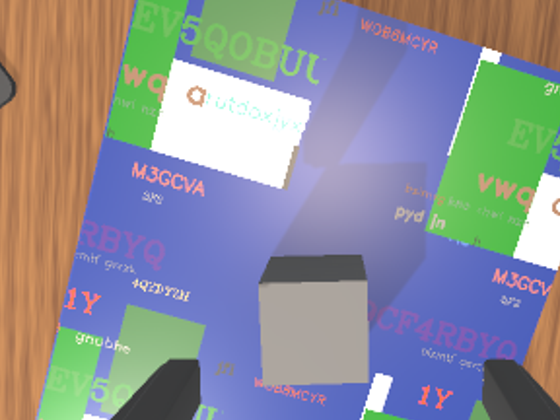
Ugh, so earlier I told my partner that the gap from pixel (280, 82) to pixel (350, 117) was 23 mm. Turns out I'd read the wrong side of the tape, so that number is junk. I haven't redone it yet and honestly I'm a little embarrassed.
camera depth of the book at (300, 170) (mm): 177
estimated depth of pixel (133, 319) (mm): 191
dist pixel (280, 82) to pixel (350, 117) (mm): 25
